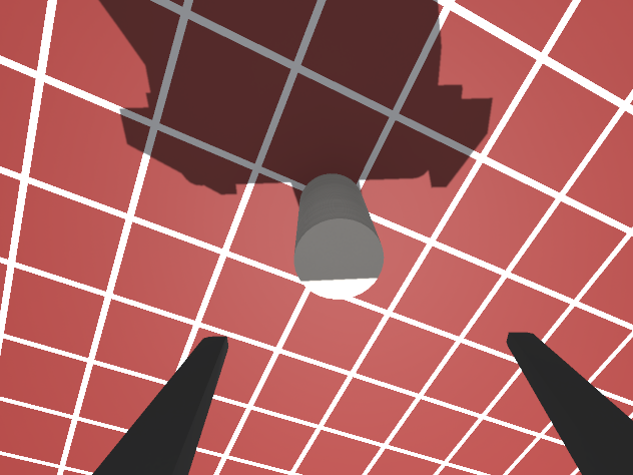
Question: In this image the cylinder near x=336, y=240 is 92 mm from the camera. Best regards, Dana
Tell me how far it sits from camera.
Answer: 92 mm

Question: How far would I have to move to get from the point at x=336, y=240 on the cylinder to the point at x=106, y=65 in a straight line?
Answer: 88 mm

